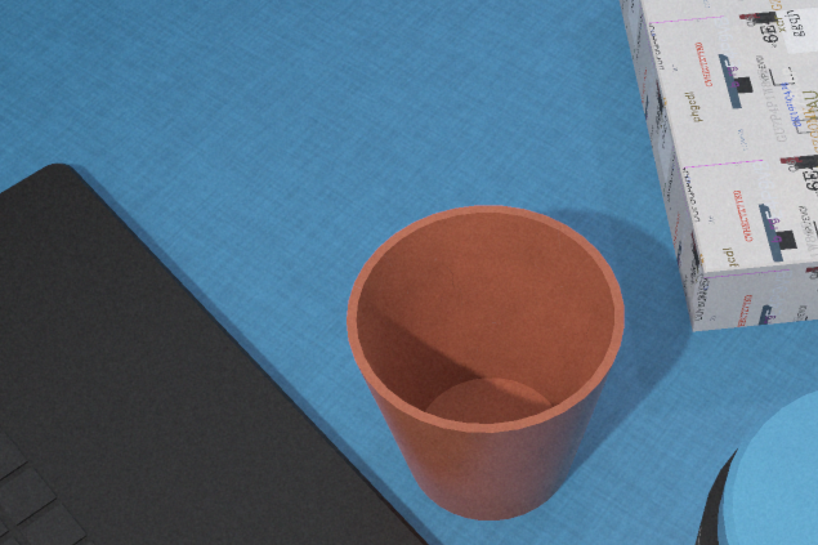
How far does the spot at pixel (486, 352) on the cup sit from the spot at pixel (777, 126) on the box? 0.141 m
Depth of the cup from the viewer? 0.479 m
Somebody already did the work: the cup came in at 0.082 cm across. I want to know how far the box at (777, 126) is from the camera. 0.503 m
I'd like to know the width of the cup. Roughly 0.082 m. The 0.082 cm figure must have the wrong number or unit.
